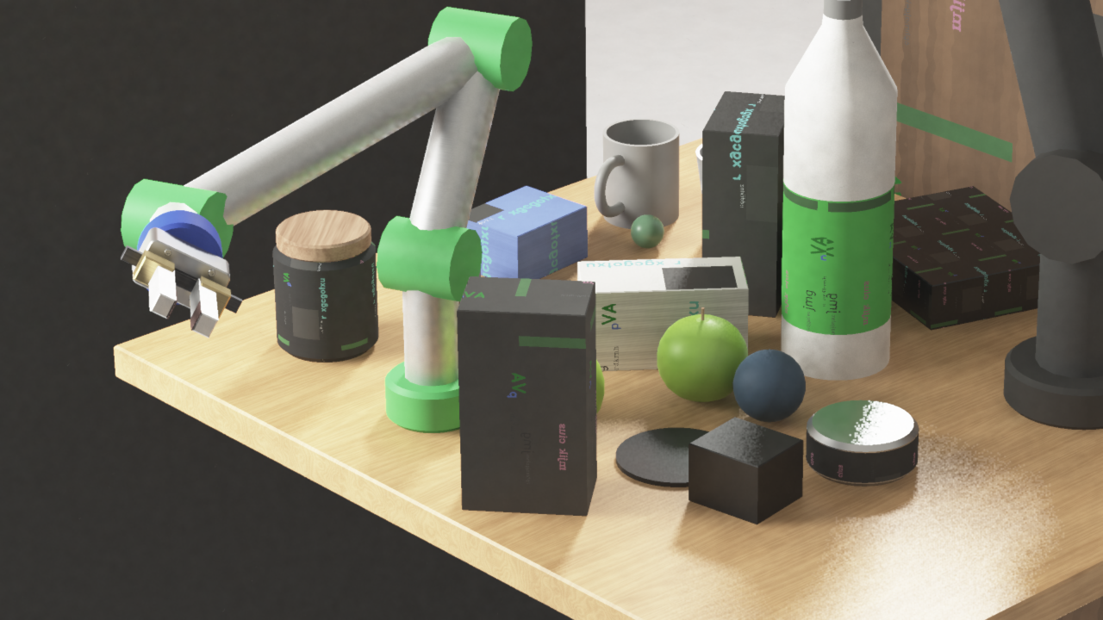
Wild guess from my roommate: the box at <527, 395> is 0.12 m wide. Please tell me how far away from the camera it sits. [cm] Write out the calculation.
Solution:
Actual size ≈ 10.0 cm
Edge pixels: (459, 397), (595, 396)
Apparent size = √((595 - 459)² + (397 - 396)²) = 136 px
Focal length ≈ 3600 px
Distance from the camera = focal length · actual size / apparent size = 3600 · 10.0 / 136 = 264.7 cm
